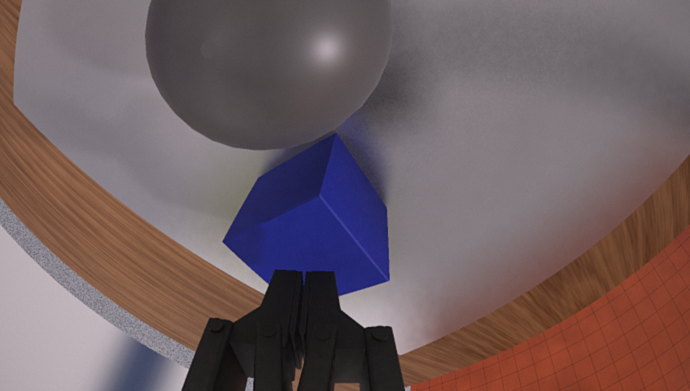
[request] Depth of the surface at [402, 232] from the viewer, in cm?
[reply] 16.6 cm
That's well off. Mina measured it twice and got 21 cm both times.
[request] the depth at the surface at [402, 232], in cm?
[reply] 21 cm
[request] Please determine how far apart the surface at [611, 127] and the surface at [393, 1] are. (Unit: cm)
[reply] 17 cm
